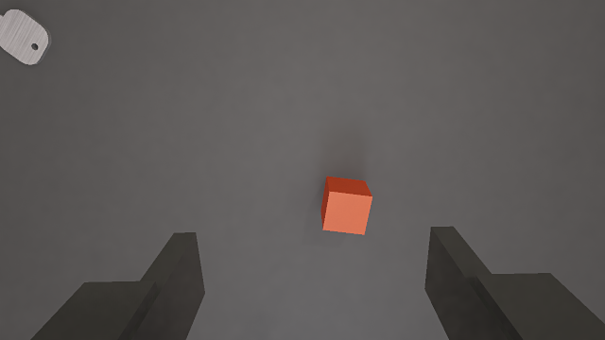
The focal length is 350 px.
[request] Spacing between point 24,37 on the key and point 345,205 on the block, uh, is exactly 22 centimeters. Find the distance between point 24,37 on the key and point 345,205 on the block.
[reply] From point 24,37 on the key to point 345,205 on the block it is 22 centimeters.
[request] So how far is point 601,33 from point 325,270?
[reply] Taking depth into account, point 601,33 and point 325,270 are 23.7 centimeters apart.
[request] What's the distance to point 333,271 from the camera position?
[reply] Point 333,271 has a depth from the camera of 27 centimeters.
